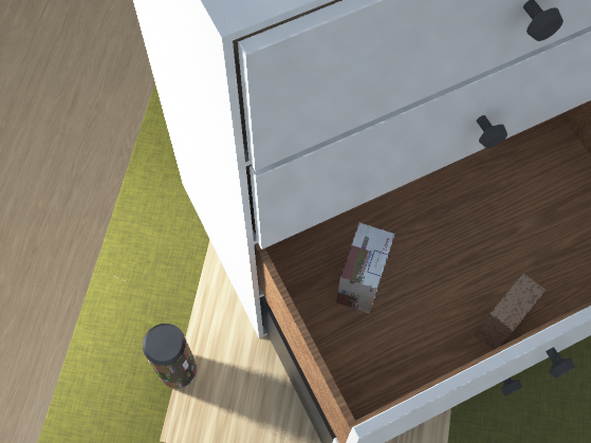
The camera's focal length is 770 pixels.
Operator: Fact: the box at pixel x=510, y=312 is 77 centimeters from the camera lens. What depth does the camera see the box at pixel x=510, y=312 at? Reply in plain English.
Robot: Based on your figure, 77 centimeters.
